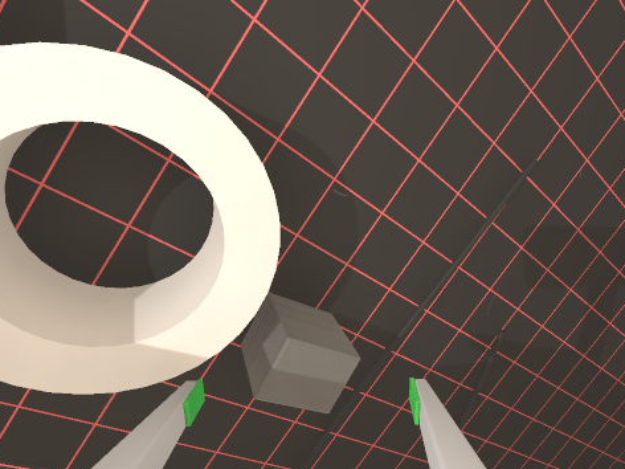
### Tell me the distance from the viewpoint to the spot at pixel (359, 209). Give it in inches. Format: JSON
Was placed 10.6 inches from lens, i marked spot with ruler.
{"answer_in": 10.6}

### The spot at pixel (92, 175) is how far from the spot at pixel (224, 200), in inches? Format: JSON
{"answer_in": 3.2}

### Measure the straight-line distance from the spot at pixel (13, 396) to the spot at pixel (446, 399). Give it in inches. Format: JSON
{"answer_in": 12.1}

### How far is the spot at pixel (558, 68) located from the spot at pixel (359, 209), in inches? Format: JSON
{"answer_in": 6.5}

